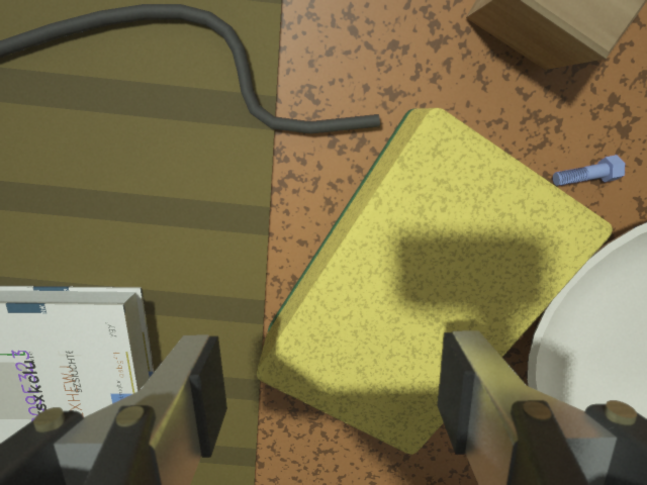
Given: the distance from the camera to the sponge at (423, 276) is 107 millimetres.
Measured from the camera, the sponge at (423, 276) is 107 millimetres away.
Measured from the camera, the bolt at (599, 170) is 121 millimetres away.
